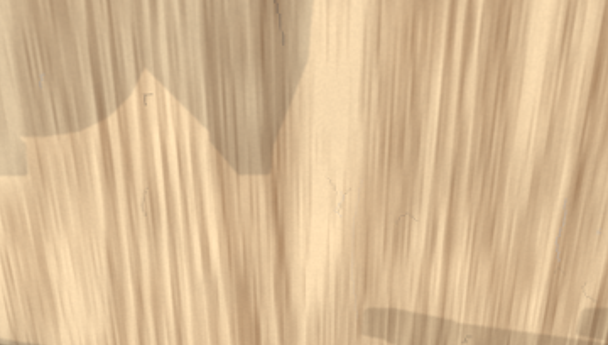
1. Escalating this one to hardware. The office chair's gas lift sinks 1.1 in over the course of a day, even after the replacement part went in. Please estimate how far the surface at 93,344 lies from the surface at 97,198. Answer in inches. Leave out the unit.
1.6
